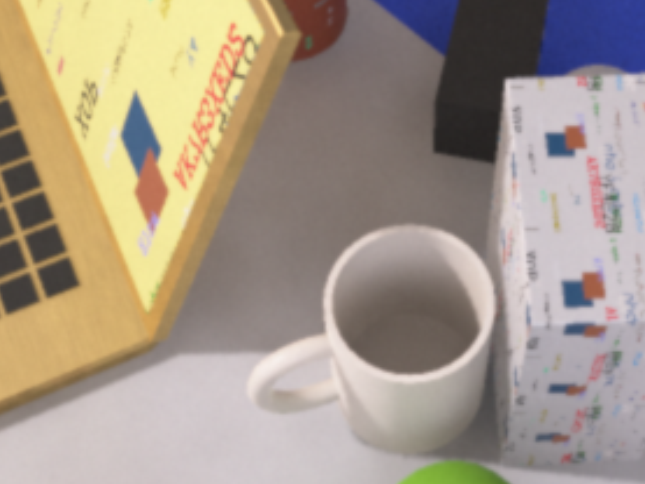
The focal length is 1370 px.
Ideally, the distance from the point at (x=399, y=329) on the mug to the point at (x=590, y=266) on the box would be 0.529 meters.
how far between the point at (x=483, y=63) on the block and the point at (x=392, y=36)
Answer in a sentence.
My estimate is 0.083 meters.

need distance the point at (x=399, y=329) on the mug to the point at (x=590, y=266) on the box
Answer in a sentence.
That's roughly 0.177 meters.

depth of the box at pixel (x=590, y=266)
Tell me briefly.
About 0.471 meters.

